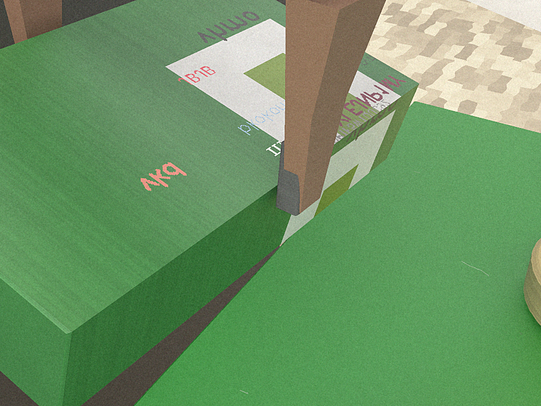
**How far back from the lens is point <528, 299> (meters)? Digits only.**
0.579

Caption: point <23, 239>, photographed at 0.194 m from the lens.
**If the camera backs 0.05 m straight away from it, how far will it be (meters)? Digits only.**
0.244

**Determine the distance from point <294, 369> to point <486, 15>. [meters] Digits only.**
3.504

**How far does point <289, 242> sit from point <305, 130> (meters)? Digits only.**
0.431

